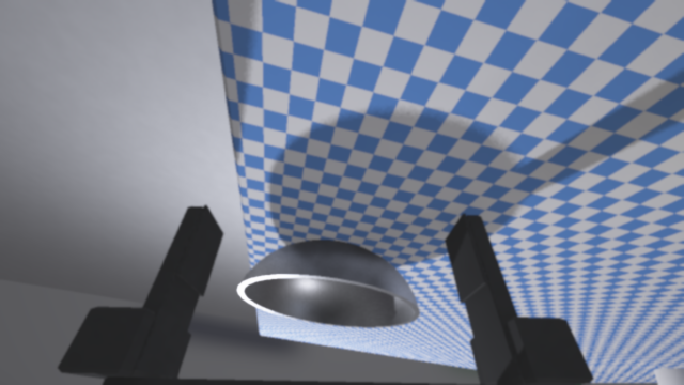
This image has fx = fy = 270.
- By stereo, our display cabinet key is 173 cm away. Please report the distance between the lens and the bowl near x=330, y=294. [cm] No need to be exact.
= 20
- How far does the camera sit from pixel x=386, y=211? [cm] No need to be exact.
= 13
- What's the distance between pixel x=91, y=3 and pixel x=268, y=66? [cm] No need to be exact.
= 99
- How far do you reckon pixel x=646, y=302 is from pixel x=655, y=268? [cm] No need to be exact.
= 6
